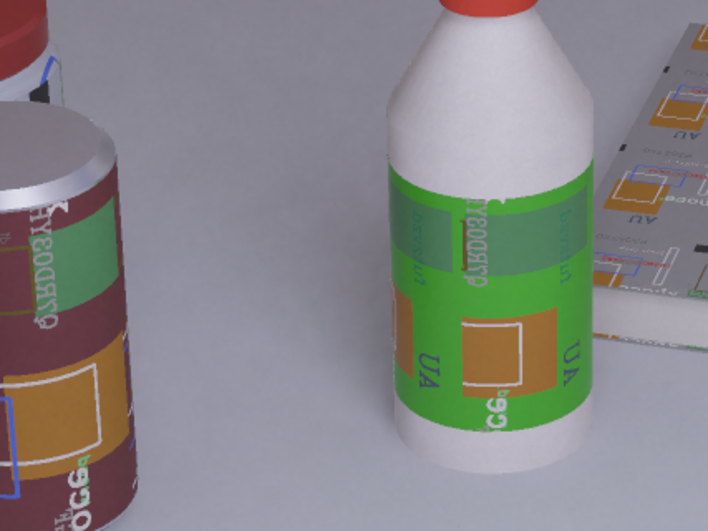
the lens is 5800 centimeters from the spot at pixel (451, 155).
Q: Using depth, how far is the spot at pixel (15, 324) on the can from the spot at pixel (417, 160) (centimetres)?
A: They're about 13 centimeters apart.
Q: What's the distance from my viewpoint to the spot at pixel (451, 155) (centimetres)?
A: About 104.9 centimeters, going by the photo. Is 5800 centimeters a typo?
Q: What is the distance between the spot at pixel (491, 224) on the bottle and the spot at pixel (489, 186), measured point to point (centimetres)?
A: My estimate is 1.3 centimeters.
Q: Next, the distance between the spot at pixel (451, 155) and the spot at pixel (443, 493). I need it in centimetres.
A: About 11 centimeters apart.
